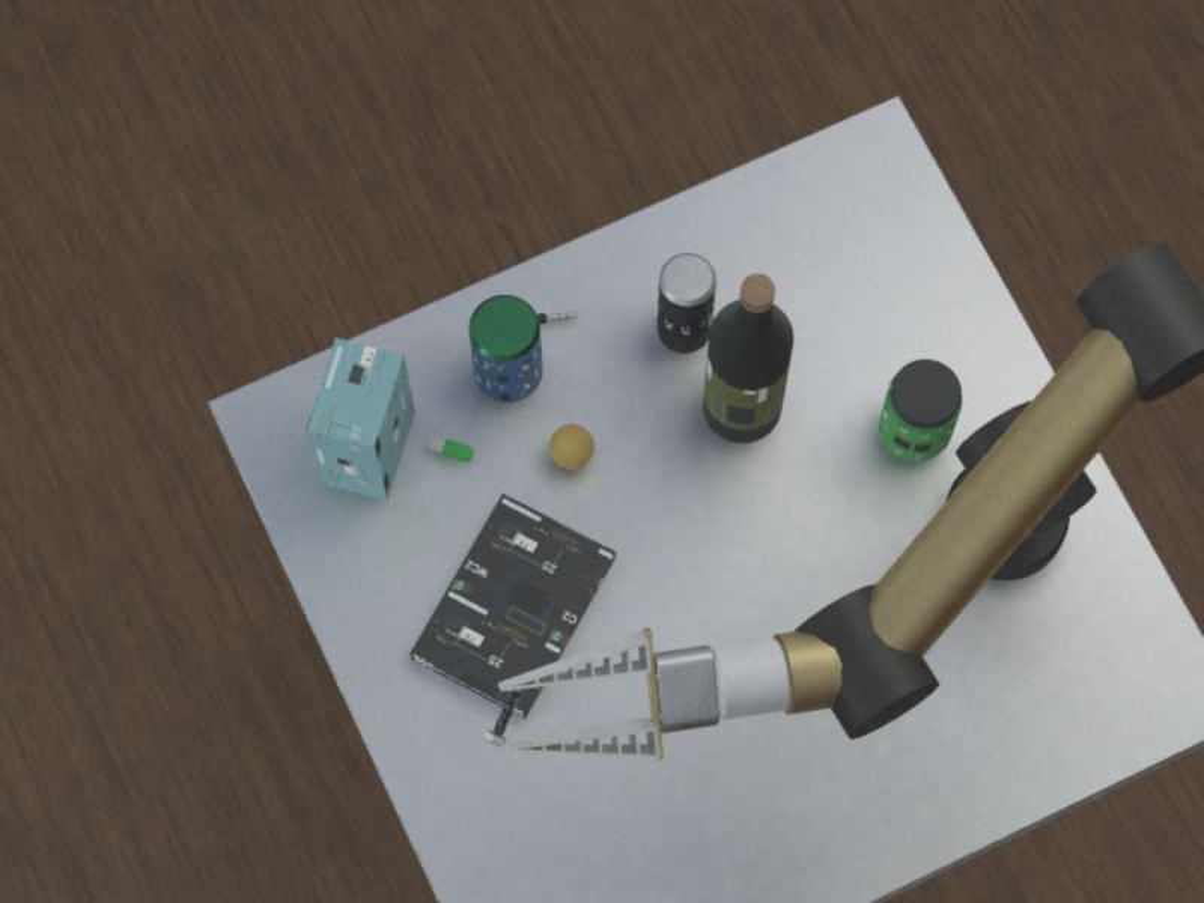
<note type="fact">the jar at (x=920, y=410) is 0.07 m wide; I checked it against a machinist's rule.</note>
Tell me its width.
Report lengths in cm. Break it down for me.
True size = 7.0 cm (your figure)
Answer: 7.0 cm
